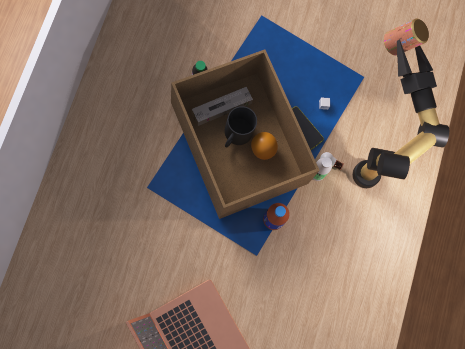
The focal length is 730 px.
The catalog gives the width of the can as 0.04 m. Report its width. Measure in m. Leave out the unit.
0.04
